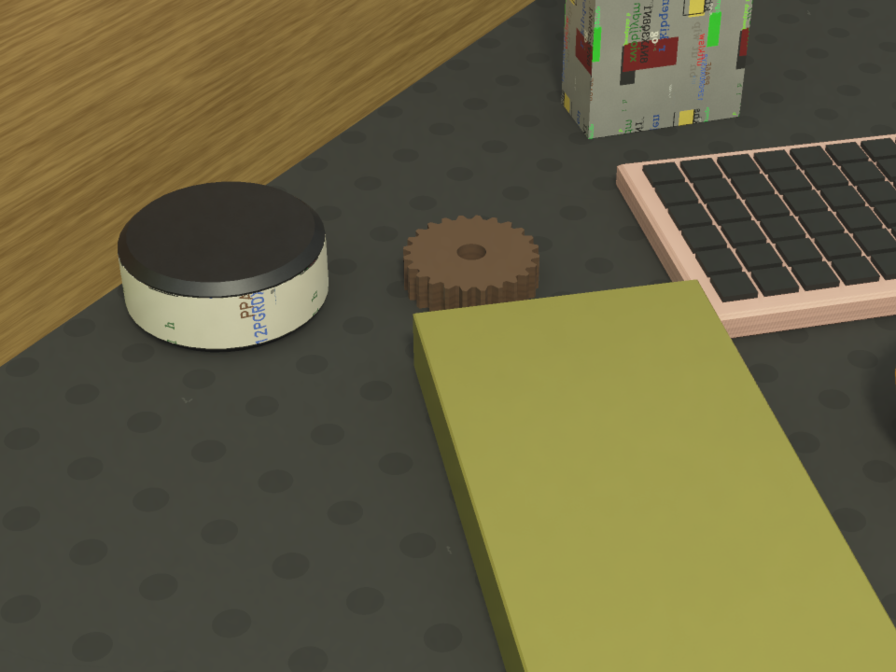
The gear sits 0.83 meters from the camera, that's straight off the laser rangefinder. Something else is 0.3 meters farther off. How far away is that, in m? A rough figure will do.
That comes to 1.13 meters.
